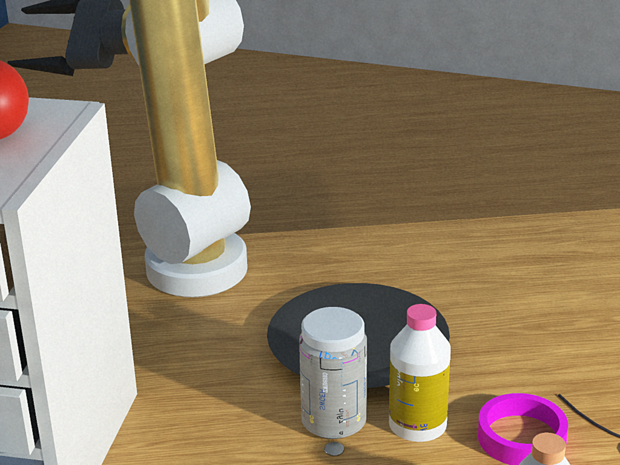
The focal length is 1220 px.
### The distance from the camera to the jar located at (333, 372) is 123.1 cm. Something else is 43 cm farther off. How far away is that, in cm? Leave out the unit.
166.1

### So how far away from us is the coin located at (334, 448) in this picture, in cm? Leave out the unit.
126.5

